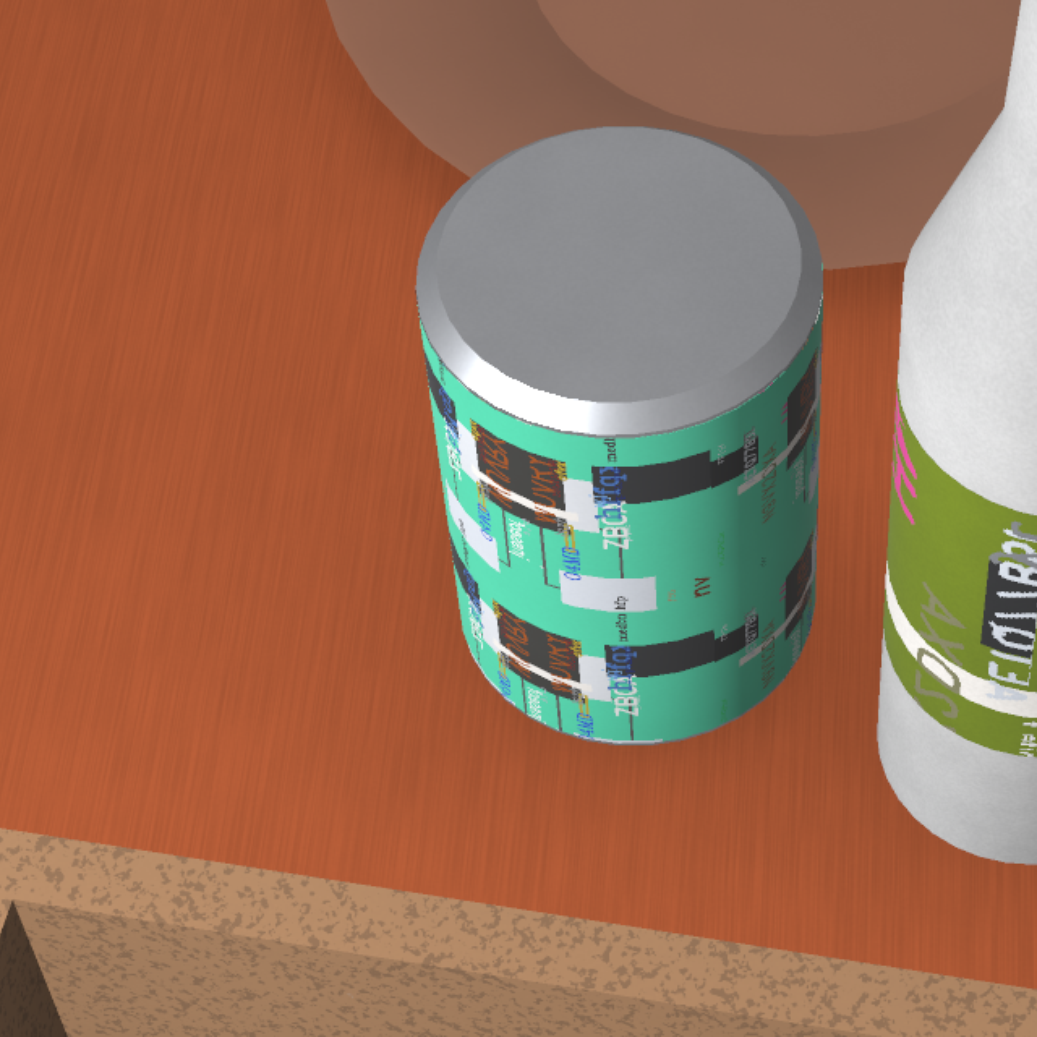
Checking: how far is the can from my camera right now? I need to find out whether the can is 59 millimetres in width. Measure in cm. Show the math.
Actual size ≈ 7.1 cm
Edges: (436, 435), (819, 435)
Apparent size = 819 - 436 = 383 px
Focal length ≈ 3060 px
Distance = focal length × actual size / apparent size = 3060 × 7.1 / 383 = 56.7 cm
